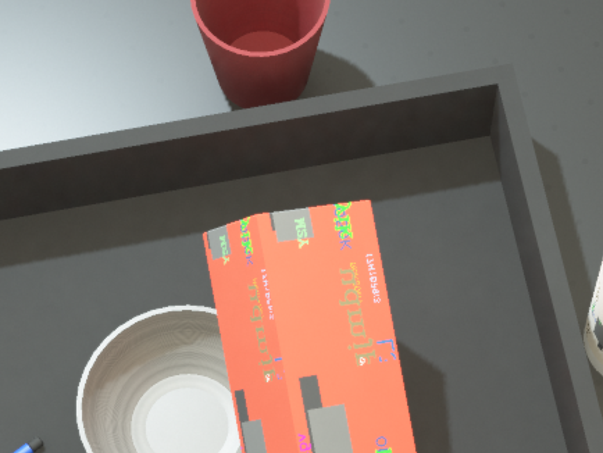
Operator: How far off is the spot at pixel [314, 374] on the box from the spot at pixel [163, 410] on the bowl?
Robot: 0.15 meters
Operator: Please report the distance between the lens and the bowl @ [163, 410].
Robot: 1.51 meters
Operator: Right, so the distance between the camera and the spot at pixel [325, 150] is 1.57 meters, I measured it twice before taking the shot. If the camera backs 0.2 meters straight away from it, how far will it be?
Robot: 1.77 meters
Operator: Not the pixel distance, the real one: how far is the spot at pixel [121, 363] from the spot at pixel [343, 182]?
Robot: 0.19 meters
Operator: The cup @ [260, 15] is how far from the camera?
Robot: 1.61 meters
